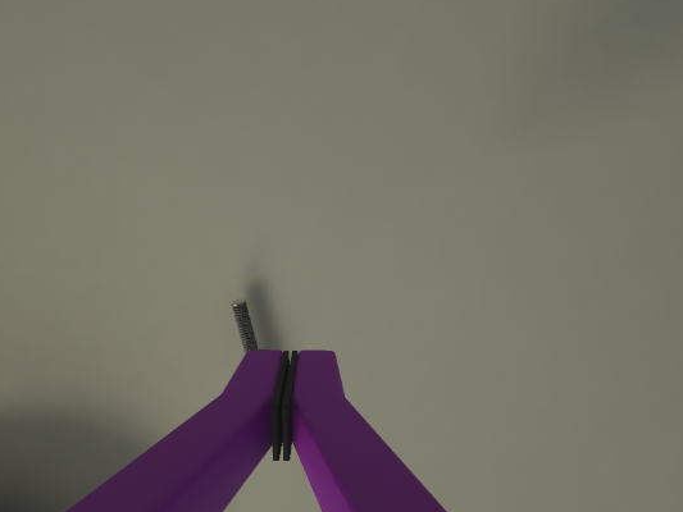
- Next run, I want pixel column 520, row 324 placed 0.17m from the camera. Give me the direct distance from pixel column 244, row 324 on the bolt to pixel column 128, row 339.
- 0.051m or so.
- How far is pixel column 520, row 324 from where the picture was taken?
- 0.195m, roughly.
